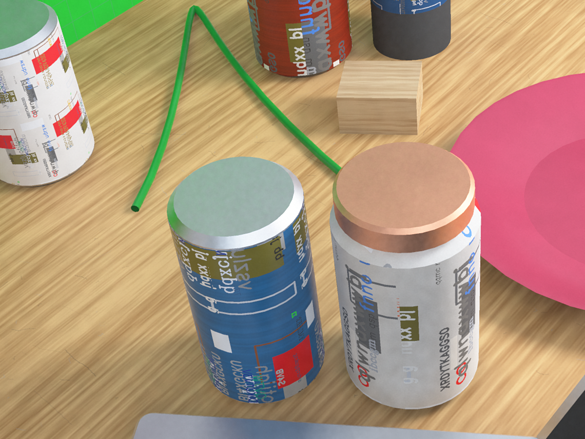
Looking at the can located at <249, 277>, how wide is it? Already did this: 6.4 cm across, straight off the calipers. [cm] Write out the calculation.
Real size = 6.4 cm (from the question)
No estimate is needed, so the answer is 6.4 cm.
